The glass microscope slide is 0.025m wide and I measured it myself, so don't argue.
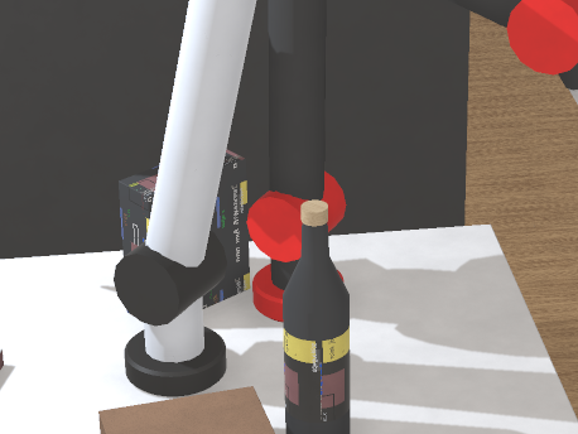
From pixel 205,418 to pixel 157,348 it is 0.17m.
